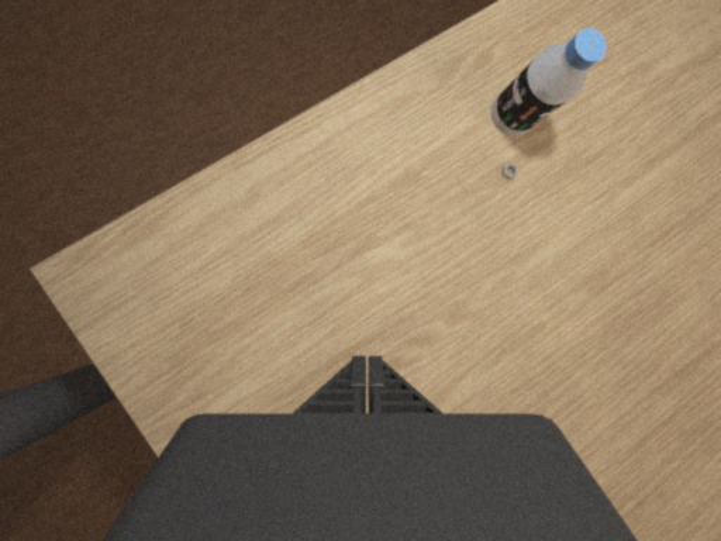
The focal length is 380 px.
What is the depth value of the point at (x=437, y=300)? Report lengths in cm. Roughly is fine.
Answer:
43 centimetres.
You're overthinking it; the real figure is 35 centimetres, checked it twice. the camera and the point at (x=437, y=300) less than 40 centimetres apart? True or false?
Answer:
True.
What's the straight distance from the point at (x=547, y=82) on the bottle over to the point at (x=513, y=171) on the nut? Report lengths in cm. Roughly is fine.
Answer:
9 centimetres.
